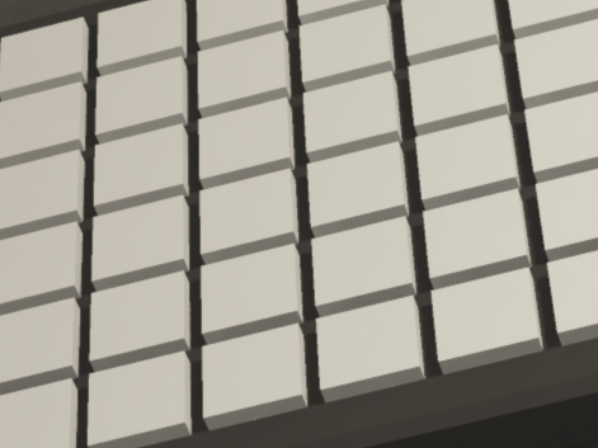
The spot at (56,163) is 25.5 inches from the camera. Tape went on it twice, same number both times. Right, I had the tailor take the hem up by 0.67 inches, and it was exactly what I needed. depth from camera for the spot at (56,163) 25.5 inches
